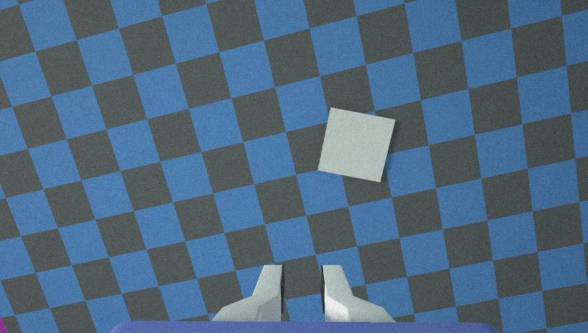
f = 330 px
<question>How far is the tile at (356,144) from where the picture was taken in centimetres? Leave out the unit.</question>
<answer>38.6</answer>
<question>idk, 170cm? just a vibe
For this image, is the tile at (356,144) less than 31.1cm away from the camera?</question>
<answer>Nope</answer>
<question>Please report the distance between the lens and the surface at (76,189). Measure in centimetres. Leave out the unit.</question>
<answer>42</answer>
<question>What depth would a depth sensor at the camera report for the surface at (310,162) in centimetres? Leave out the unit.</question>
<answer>39.9</answer>
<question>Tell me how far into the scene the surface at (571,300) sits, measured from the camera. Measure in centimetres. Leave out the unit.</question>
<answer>41.5</answer>
